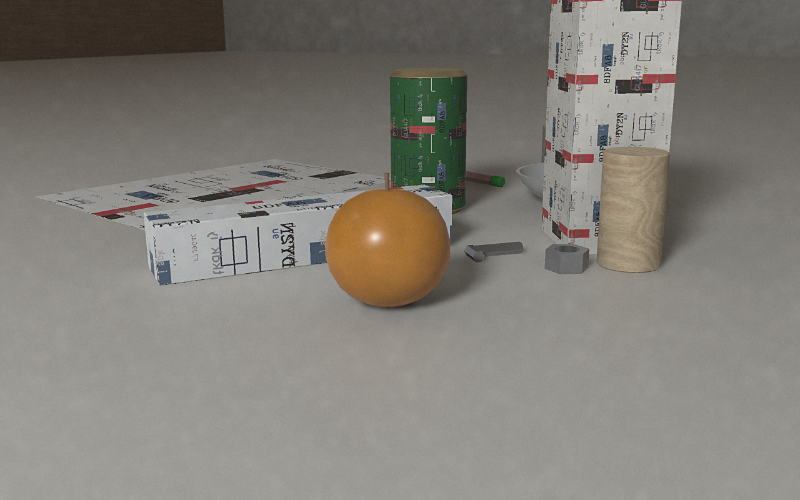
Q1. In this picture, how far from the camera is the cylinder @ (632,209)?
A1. approx. 522 mm

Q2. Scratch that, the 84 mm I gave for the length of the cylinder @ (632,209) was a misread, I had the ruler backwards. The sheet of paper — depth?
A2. approx. 816 mm

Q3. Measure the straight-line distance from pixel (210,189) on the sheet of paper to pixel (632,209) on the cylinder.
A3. approx. 452 mm

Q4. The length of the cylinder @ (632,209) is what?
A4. approx. 82 mm

